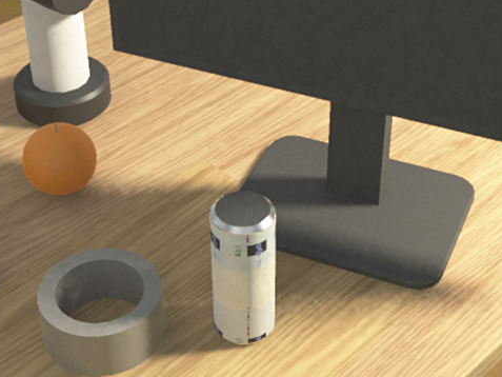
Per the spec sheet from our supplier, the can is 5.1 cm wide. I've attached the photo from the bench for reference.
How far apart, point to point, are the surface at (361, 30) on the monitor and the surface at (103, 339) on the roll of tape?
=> 34.3 cm.
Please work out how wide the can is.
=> 5.1 cm.
